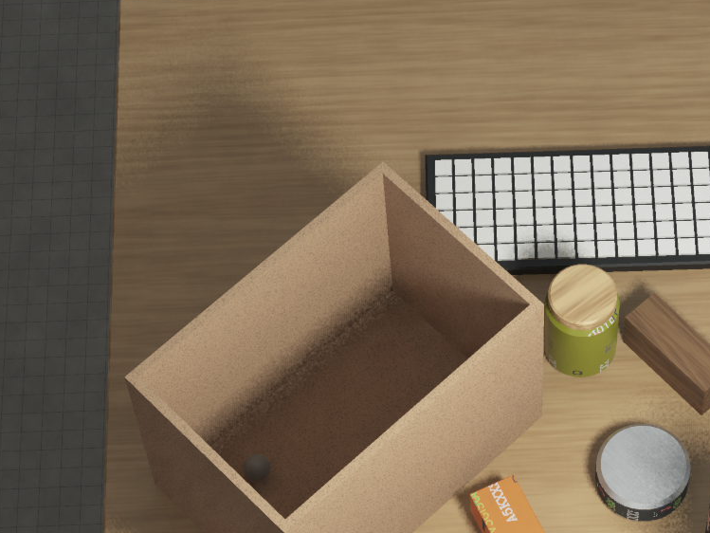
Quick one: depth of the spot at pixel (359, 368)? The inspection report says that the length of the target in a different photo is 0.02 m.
Maybe 2.56 m.

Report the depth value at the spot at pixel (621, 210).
It's about 2.61 m away.

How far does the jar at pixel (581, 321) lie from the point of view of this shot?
About 2.45 m from the camera.

